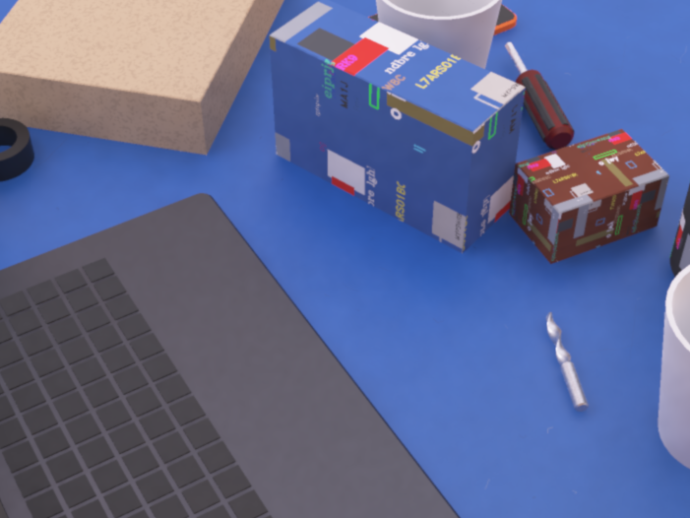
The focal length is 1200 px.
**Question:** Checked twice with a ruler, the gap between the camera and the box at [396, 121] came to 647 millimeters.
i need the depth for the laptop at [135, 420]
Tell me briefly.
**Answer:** Depth: 582 millimeters.

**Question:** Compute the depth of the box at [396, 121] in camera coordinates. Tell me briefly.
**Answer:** From what you told me, 647 millimeters.

